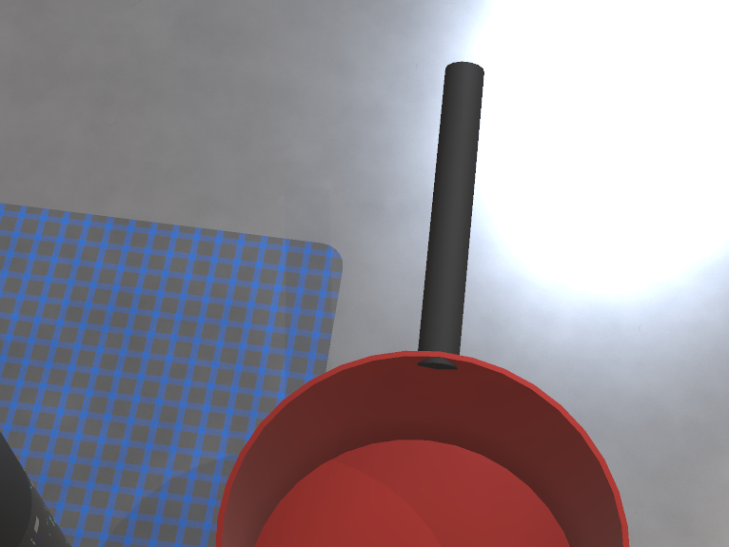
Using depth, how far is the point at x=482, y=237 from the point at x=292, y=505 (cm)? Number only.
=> 21
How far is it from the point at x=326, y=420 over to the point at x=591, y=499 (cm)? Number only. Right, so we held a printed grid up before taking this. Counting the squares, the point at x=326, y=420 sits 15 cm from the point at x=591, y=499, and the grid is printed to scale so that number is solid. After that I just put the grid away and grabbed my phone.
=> 15
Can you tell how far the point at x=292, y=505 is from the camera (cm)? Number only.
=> 80
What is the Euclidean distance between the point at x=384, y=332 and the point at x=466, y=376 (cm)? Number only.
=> 13
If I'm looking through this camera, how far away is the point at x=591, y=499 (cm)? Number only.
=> 73
